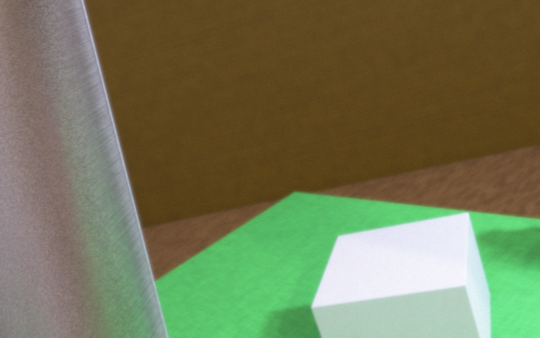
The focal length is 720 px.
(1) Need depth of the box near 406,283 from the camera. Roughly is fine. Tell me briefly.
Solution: In camera coordinates, the box near 406,283 has a depth of 24 inches.
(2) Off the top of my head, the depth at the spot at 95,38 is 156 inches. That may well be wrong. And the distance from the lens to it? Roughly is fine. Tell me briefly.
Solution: Along the camera's viewing axis, the spot at 95,38 is 143 inches out.
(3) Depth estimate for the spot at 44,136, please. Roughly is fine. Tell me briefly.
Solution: The camera sees the spot at 44,136 at a depth of 8 inches.
